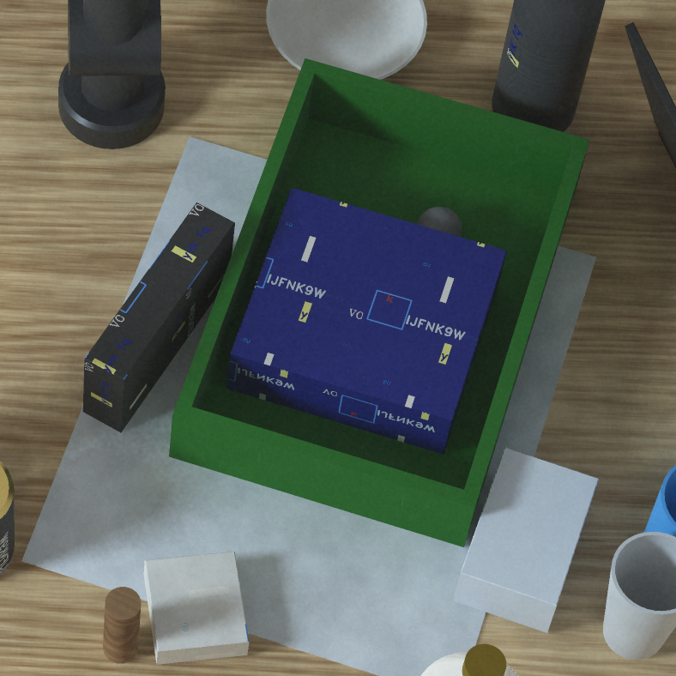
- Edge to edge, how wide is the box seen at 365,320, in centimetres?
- approx. 20 cm
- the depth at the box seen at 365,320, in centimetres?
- approx. 270 cm
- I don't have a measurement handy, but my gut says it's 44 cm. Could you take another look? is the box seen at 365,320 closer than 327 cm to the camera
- yes
